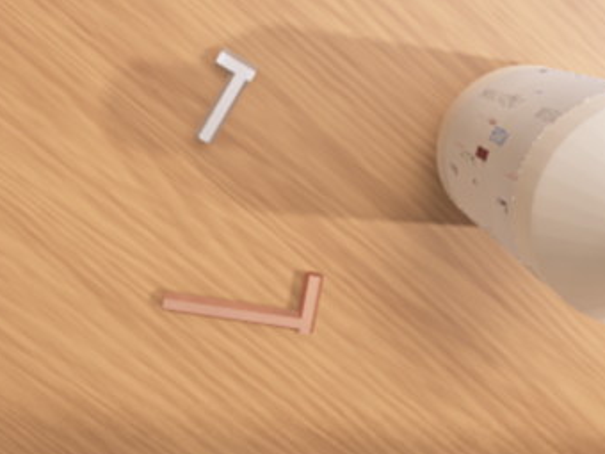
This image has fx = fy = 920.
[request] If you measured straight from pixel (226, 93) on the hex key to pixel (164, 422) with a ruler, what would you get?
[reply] roughly 139 mm
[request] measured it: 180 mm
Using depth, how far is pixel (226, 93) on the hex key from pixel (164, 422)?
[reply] 180 mm
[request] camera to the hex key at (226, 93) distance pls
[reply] roughly 439 mm
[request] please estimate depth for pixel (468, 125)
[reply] roughly 418 mm
